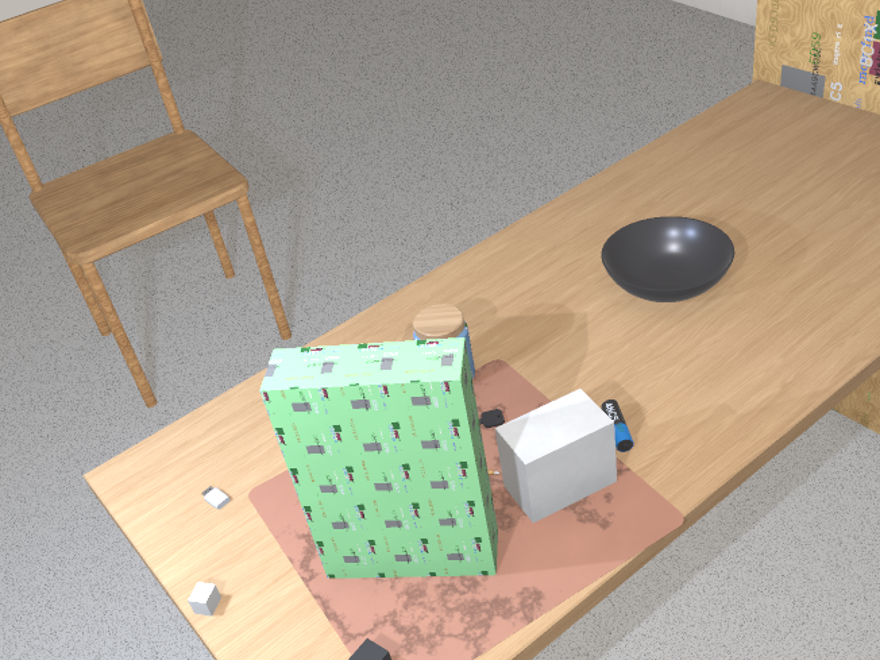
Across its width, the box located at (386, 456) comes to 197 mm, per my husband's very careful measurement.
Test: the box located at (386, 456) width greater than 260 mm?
no
